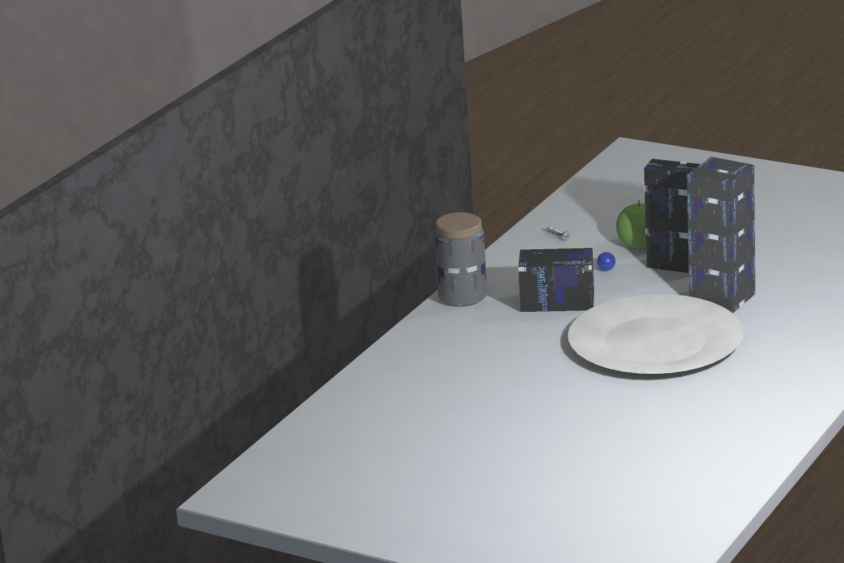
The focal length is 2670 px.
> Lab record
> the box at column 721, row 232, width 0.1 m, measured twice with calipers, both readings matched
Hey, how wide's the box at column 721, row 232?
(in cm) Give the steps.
Actual size ≈ 10.0 cm, as given
Answer: 10.0 cm
